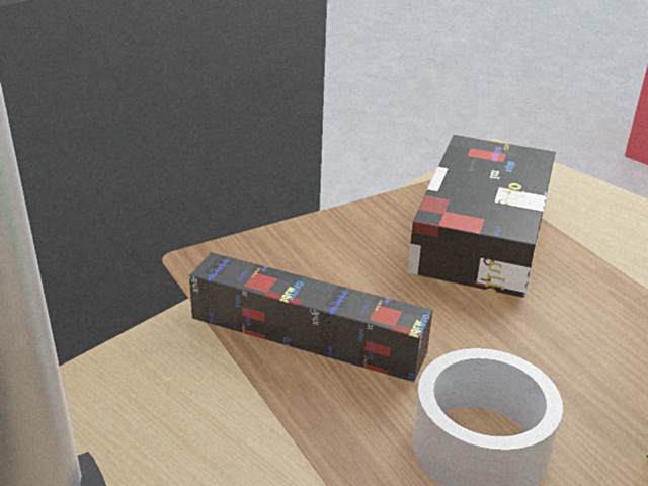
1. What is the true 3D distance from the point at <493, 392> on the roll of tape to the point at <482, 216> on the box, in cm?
roughly 18.7 centimetres
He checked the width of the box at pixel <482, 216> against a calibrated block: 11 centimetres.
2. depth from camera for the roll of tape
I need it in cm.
roughly 64.3 centimetres
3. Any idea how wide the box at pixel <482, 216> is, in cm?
11 centimetres
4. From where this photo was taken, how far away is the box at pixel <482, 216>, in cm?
roughly 77.9 centimetres
